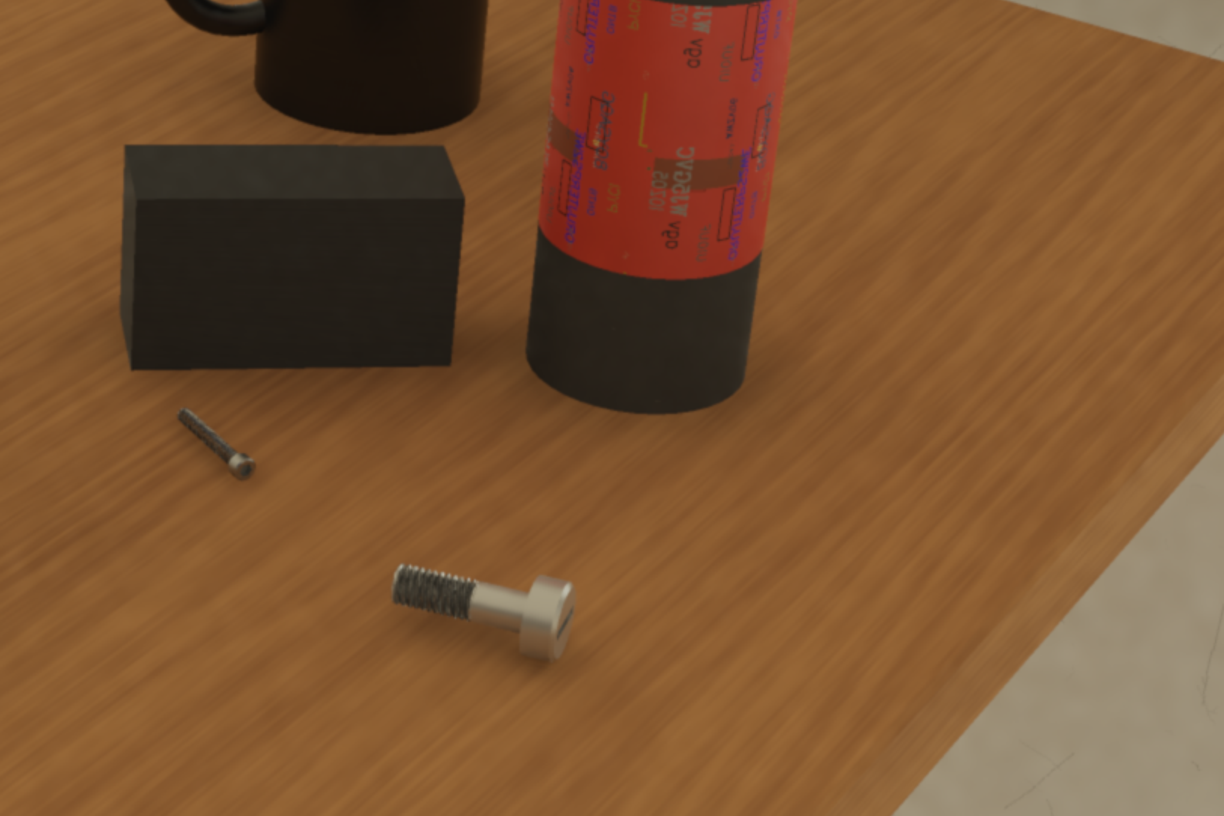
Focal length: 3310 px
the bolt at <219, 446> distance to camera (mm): 829
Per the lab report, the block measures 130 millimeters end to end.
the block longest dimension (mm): 130
